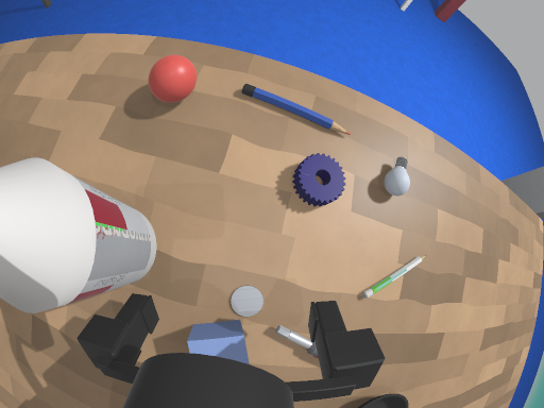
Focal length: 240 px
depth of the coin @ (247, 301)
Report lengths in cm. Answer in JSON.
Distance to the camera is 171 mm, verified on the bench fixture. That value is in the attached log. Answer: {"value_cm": 17.1}
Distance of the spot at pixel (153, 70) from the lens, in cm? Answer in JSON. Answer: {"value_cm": 15.4}
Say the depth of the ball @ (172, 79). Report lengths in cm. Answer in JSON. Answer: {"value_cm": 15.6}
